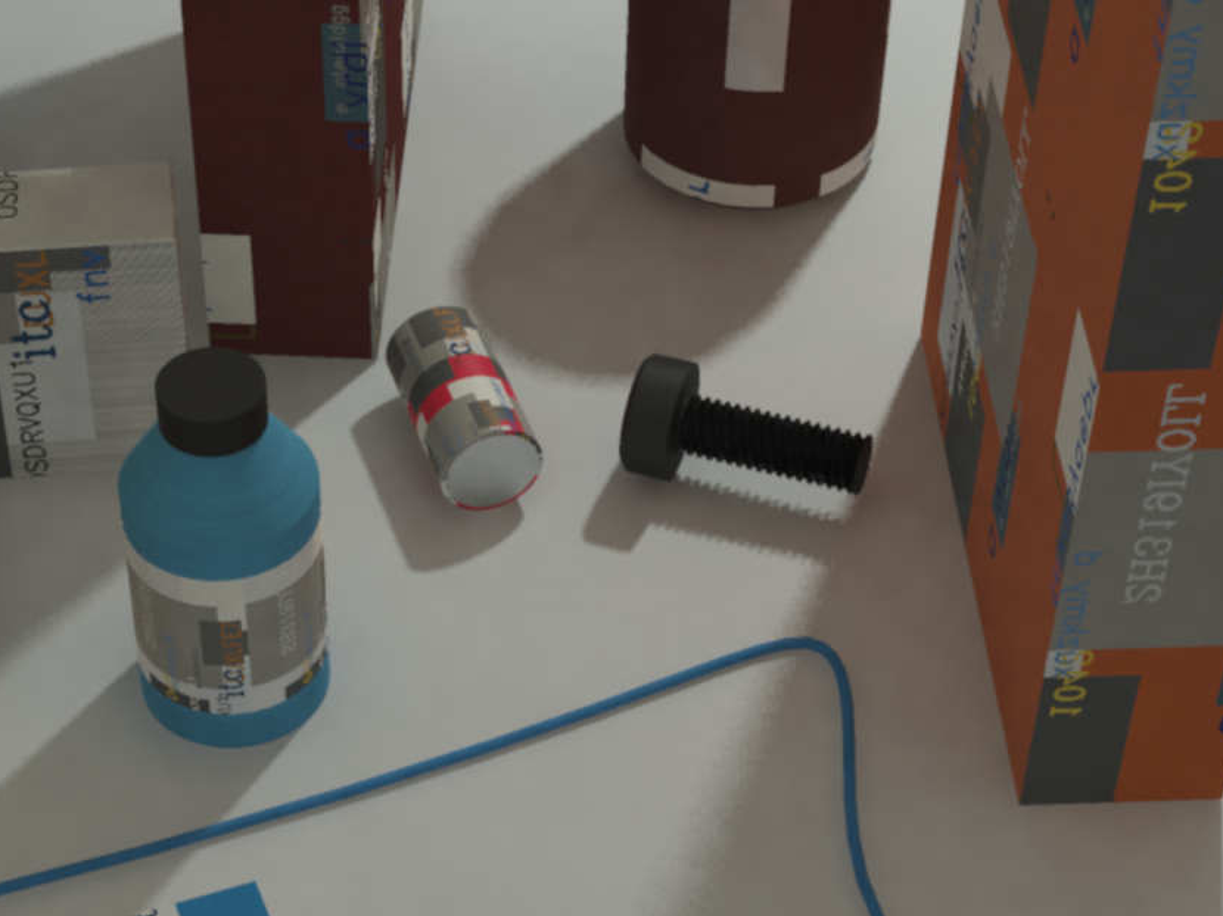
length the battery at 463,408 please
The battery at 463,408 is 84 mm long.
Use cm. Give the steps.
True size ~ 8.4 cm, as given
Answer: 8.4 cm
